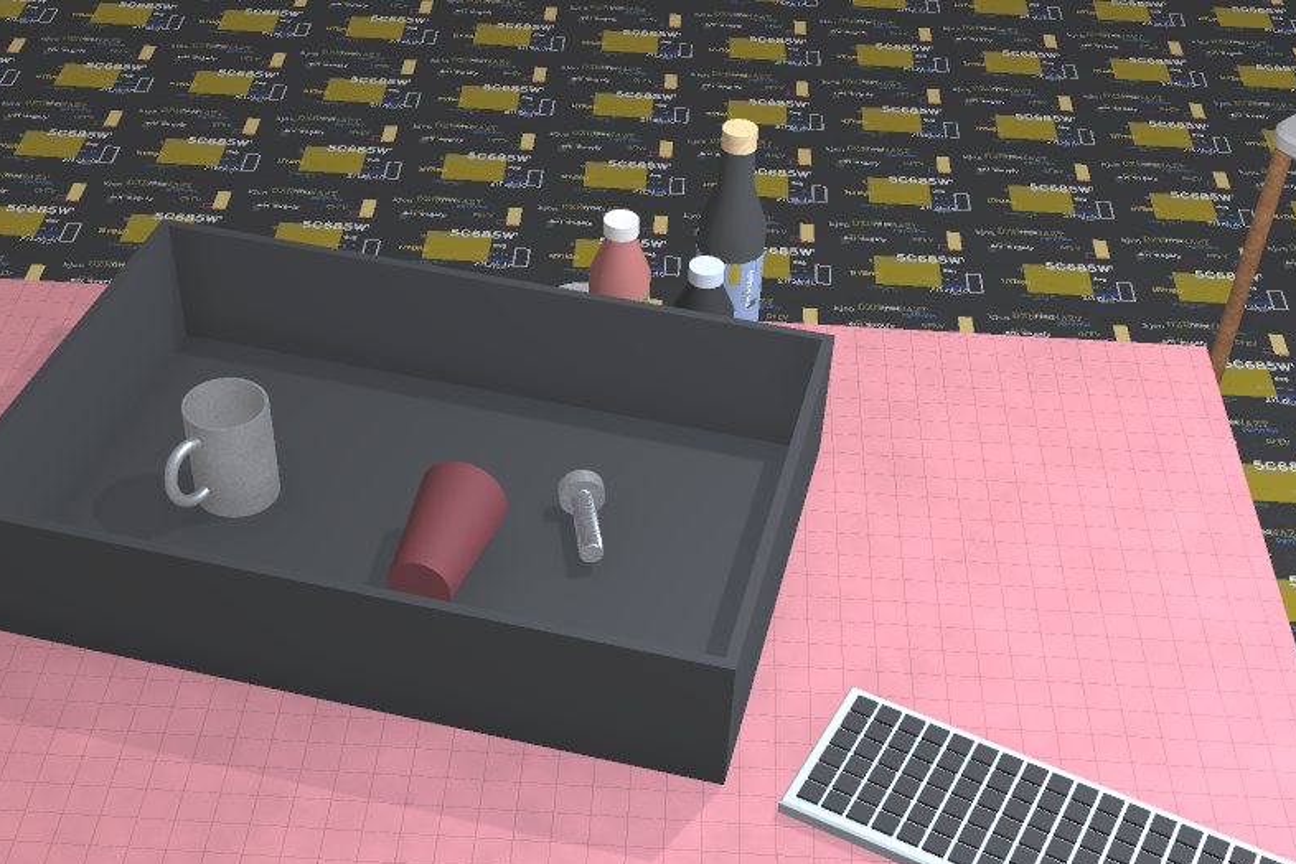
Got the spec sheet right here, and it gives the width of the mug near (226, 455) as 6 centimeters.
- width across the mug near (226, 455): 6 centimeters.
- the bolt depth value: 115 centimeters.
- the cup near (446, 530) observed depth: 108 centimeters.
